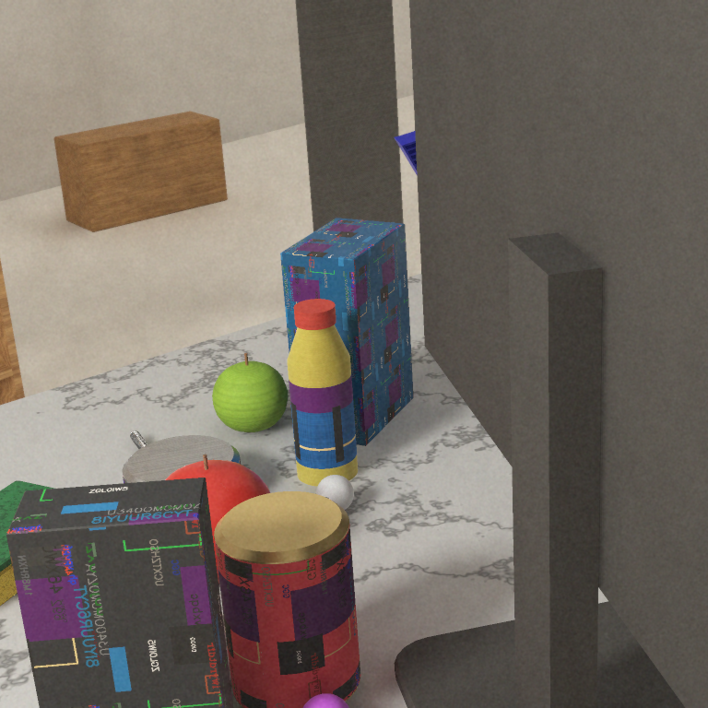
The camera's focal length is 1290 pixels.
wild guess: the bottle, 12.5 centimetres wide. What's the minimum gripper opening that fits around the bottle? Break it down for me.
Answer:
Distance from the camera ~ 95.3 cm
Opposite edges: (290, 394), (351, 389)
Size in the image = sqrt((351 - 290)**2 + (394 - 389)**2) = 61 px
Actual size = distance from the camera * size in the image / focal length = 95.3 * 61 / 1290 = 4.5 cm
